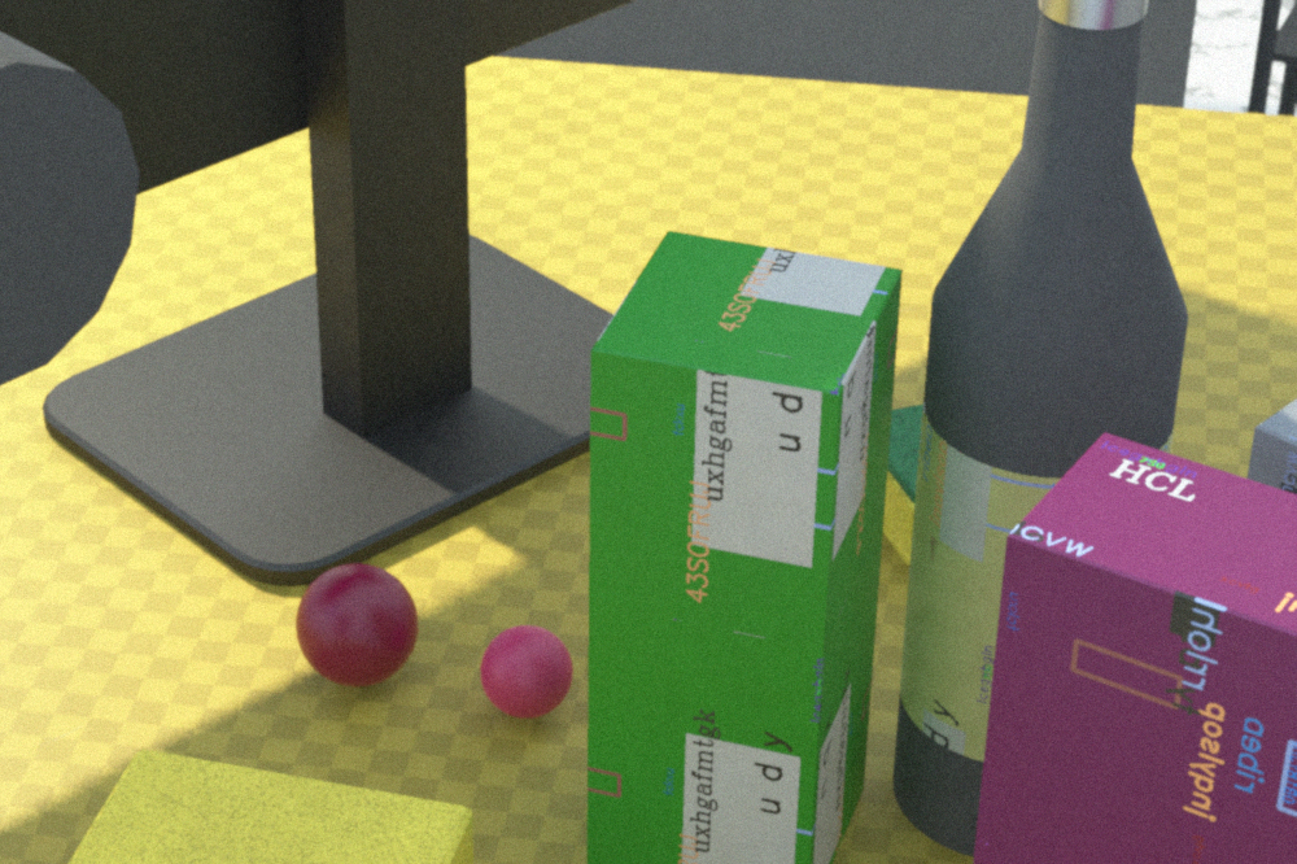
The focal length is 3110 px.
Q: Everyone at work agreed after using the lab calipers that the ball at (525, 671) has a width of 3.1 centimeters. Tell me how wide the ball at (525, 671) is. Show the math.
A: Physical span ≈ 3.1 cm (from the question)
No estimate is needed, so the answer is 3.1 cm.
